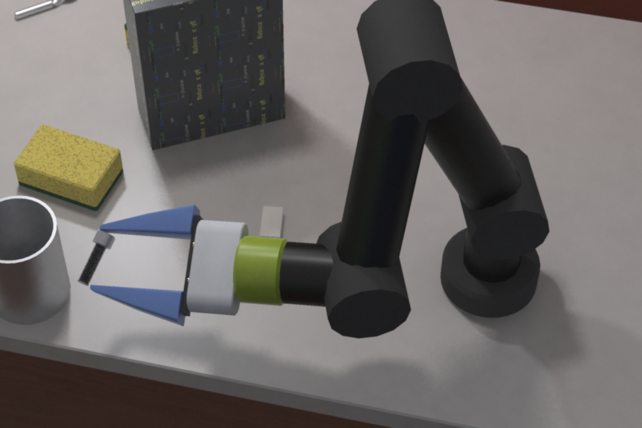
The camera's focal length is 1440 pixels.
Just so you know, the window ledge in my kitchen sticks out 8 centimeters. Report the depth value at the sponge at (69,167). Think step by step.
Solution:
Real size ≈ 7.0 cm
Edge pixels: (57, 198), (79, 136)
Size in pixels = sqrt((79 - 57)^2 + (198 - 136)^2) = 66 px
Distance from the camera = focal length * real size / size in pixels = 1440 * 7.0 / 66 = 152.7 cm
